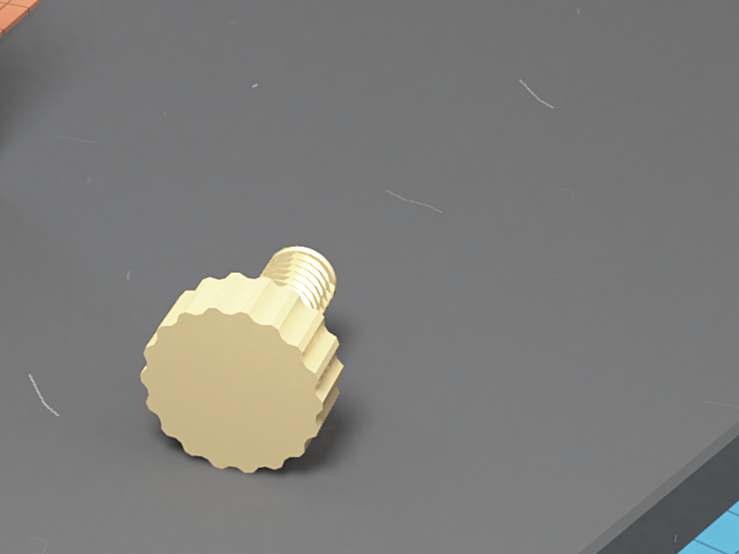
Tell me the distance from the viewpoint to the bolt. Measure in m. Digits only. 0.656
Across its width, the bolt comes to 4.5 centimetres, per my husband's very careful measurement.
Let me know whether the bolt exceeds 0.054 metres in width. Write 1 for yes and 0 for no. 0
